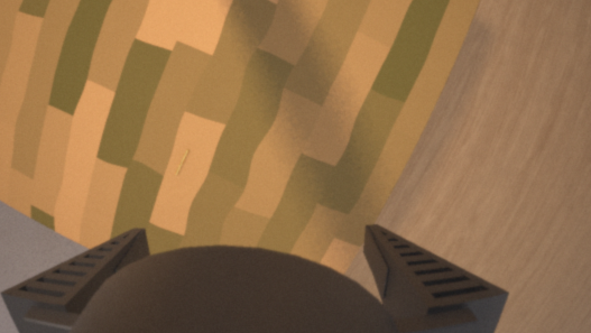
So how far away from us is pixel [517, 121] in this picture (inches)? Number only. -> 51.7
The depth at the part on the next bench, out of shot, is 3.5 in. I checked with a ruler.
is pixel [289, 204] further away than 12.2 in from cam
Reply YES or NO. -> YES
